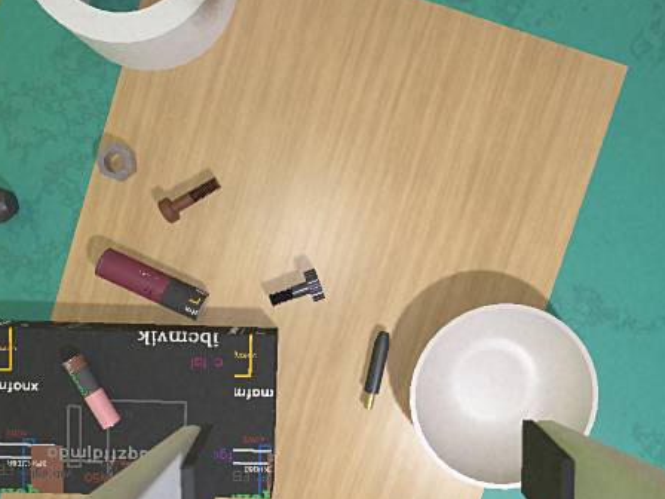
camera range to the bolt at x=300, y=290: 30.4 cm
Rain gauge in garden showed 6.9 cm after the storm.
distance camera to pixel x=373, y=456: 32.4 cm
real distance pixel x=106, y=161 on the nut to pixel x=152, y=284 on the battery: 7.9 cm
